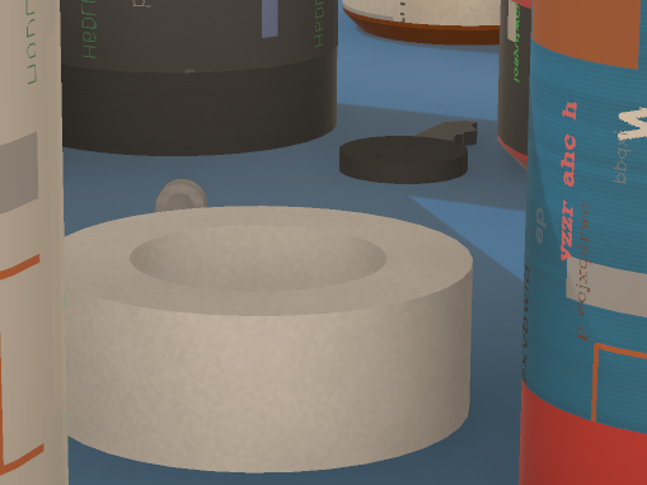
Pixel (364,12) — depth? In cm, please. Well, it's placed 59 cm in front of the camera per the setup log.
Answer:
59 cm
